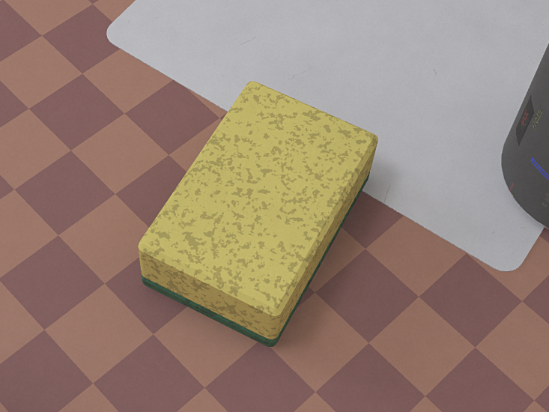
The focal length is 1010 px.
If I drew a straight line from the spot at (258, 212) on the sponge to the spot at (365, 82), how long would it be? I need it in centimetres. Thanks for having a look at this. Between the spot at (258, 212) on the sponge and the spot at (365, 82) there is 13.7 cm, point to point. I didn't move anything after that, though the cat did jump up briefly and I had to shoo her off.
13.7 cm
